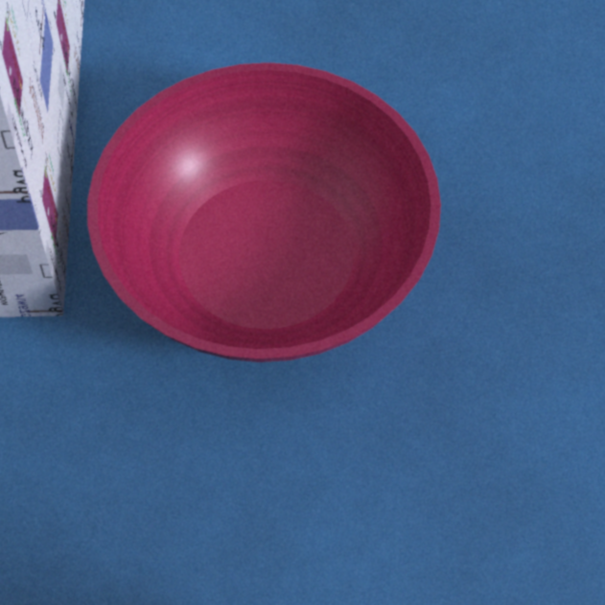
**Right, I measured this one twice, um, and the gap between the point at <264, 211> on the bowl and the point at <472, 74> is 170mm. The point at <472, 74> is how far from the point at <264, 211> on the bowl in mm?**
170

